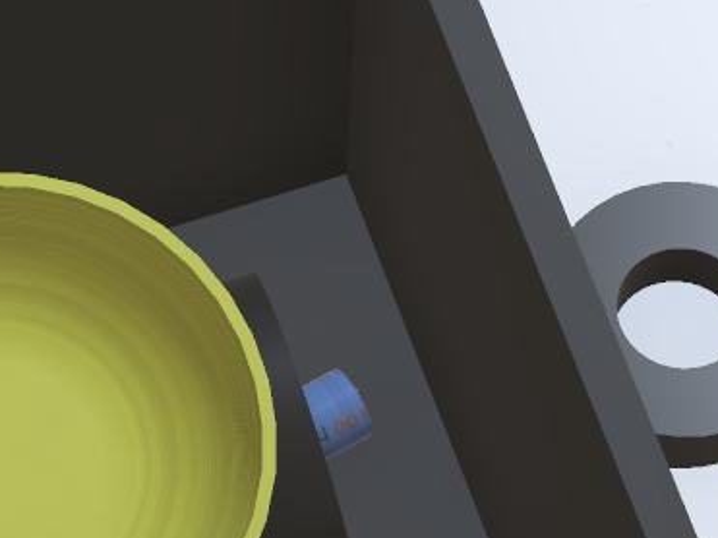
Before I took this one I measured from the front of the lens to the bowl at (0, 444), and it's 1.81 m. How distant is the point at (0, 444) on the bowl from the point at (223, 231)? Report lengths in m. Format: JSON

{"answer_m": 0.22}

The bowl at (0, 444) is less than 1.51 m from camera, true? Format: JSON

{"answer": false}

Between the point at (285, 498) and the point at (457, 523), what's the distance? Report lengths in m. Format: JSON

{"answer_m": 0.16}

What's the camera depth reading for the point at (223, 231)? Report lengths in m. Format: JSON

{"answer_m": 2.02}

